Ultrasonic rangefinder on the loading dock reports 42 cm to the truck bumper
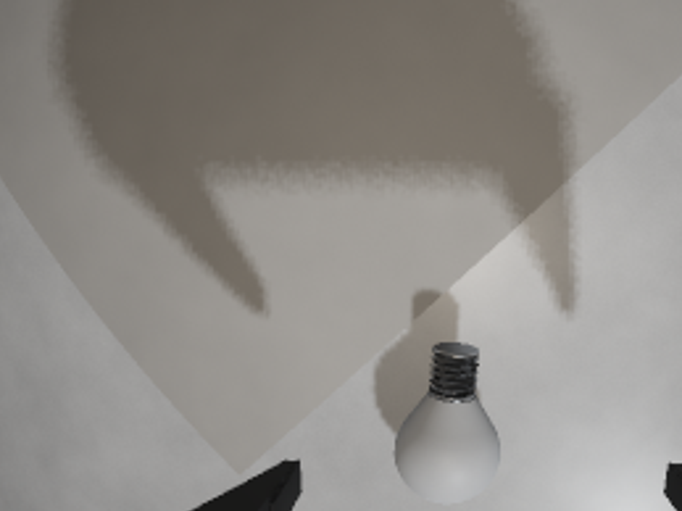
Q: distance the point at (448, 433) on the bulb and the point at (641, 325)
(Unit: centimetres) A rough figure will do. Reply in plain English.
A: About 9 cm, straight-line.
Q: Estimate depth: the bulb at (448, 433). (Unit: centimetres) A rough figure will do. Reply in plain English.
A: Looks like 19 cm.
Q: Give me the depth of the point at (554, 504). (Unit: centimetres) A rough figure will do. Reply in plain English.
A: Around 22 cm.
